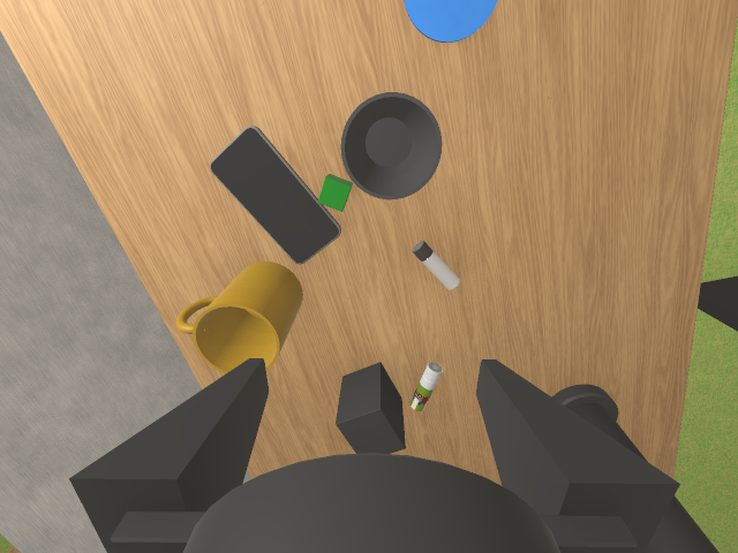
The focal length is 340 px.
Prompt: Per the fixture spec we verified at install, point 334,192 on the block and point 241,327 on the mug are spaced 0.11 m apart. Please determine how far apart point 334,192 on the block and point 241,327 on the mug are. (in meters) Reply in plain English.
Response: The stated value is 0.11 meters.

